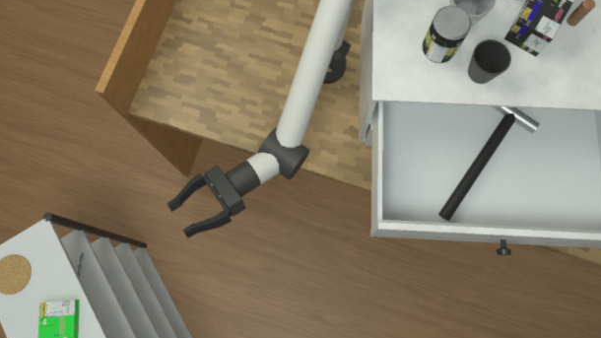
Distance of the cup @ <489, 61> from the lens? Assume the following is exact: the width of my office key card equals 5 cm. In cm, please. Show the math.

True size ≈ 7.1 cm
Edges: (472, 57), (507, 68)
Apparent size = √((507 − 472)² + (68 − 57)²) = 37 px
Focal length ≈ 600 px
Depth = focal length × true size / apparent size = 600 × 7.1 / 37 = 115.1 cm
